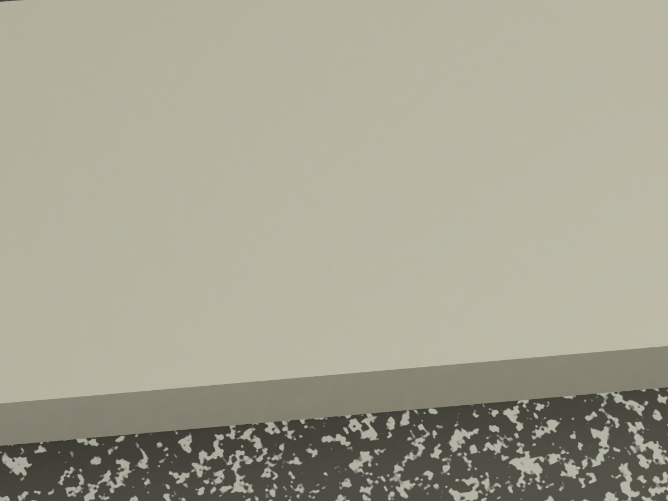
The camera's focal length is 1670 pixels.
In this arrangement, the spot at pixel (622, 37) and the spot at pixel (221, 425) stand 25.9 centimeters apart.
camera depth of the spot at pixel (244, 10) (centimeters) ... 78.2
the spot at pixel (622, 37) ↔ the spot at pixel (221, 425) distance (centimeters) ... 25.9
